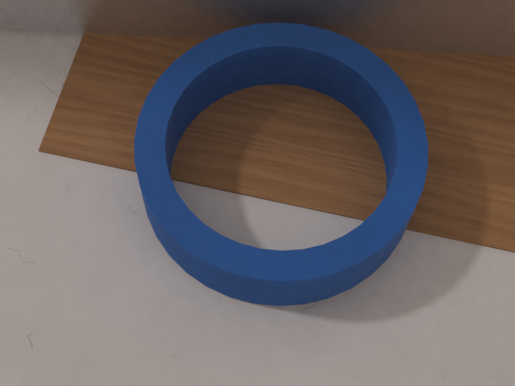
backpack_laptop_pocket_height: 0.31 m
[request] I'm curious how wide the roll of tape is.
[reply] 0.095 m
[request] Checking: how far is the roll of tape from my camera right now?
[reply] 0.306 m
